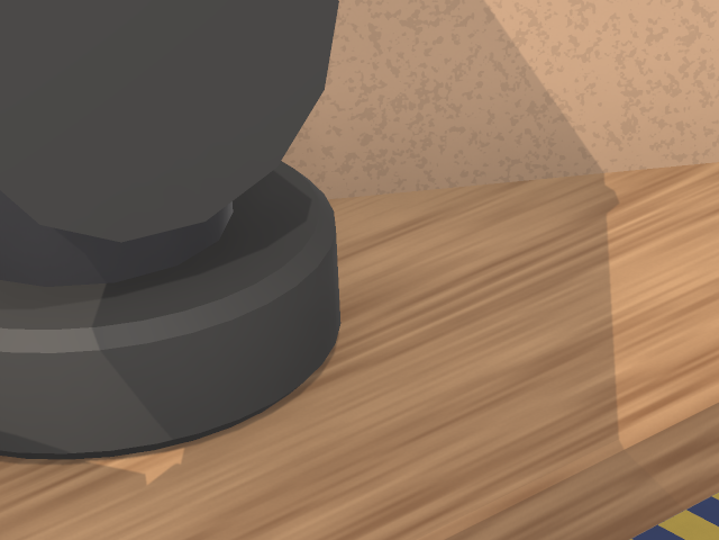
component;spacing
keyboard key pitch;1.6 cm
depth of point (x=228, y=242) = 61 cm
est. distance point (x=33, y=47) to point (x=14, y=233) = 6.3 cm
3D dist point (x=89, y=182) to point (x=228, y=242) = 5.9 cm
